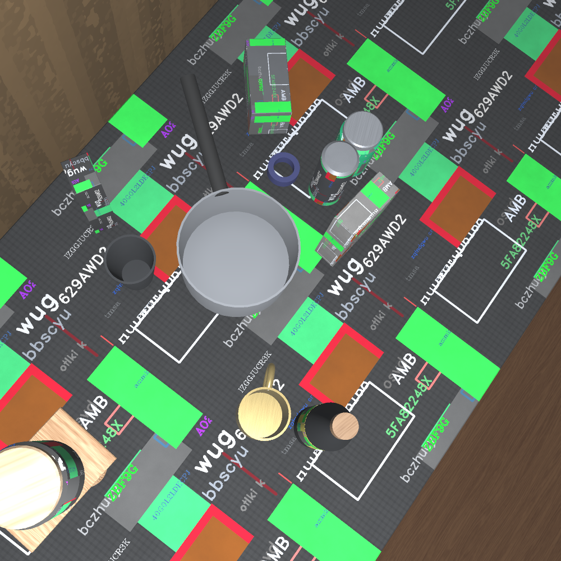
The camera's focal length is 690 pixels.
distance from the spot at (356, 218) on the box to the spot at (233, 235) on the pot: 0.226 m
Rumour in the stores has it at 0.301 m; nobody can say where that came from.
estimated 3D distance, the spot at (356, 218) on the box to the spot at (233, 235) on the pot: 0.226 m
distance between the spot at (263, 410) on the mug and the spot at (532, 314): 0.442 m
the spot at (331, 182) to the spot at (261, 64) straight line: 0.217 m
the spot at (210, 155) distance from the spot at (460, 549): 1.427 m
